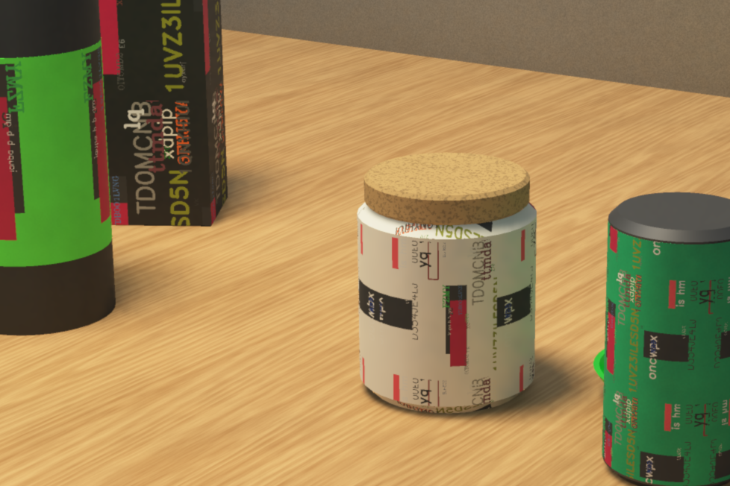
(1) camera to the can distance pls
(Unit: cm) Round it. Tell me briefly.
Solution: Measured from the camera, the can is 79cm away.
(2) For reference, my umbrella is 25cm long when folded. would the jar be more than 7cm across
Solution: yes
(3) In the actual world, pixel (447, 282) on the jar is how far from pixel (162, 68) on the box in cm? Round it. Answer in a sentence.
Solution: Measured in 3D, the distance from pixel (447, 282) on the jar to pixel (162, 68) on the box is 36cm.
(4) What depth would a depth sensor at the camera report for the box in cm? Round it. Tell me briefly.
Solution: The box sits 117cm from the camera.
